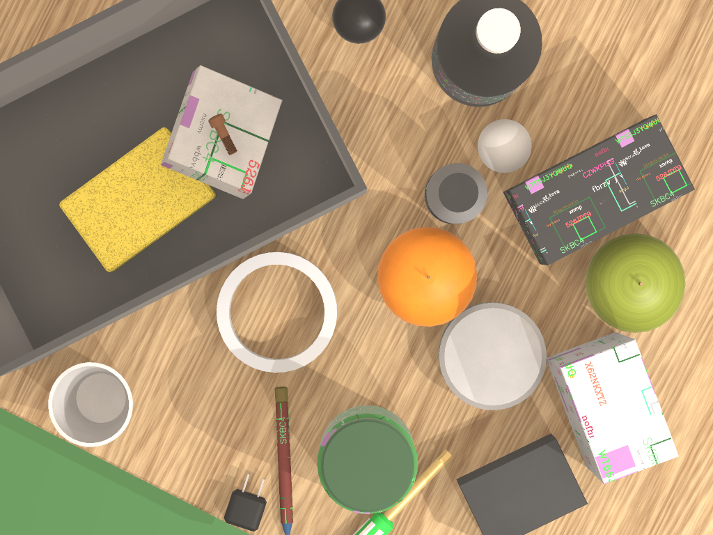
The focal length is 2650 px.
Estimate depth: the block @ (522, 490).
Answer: Roughly 2.07 meters.
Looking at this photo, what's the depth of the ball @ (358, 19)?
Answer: Roughly 2.08 meters.
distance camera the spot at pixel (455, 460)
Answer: Roughly 2.13 meters.
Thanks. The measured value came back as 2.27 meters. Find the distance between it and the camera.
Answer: 2.27 meters.
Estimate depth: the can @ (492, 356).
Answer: Roughly 2.23 meters.
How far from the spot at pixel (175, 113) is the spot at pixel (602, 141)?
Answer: Roughly 0.37 meters.
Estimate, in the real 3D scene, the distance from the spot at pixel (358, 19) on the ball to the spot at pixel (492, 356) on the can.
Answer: Roughly 0.3 meters.
